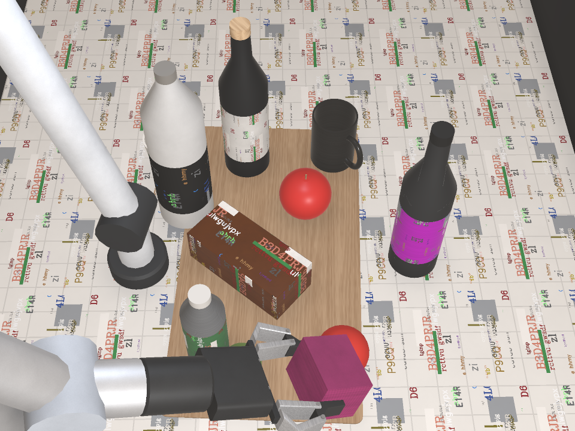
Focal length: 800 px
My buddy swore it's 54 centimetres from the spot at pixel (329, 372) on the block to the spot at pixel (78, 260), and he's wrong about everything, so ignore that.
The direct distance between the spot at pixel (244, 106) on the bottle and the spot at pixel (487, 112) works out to 49 centimetres.
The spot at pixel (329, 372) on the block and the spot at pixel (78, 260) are 59 centimetres apart.
